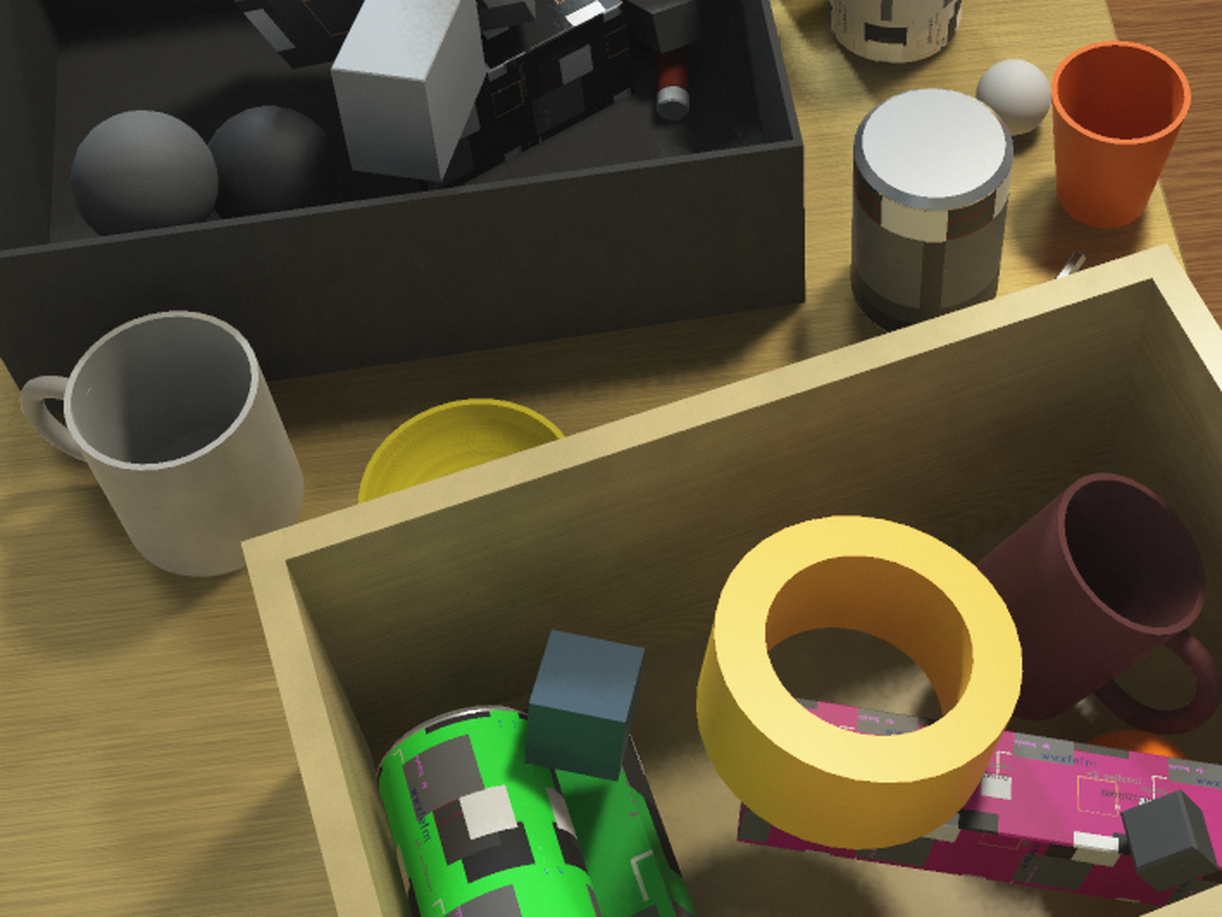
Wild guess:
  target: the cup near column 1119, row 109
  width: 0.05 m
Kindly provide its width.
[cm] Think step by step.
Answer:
Depth ≈ 97.7 cm
Opposite edges: (1053, 135), (1176, 135)
Apparent size = 1176 - 1053 = 123 px
Focal length ≈ 2010 px
Actual size = depth × apparent size / focal length = 97.7 × 123 / 2010 = 6.0 cm
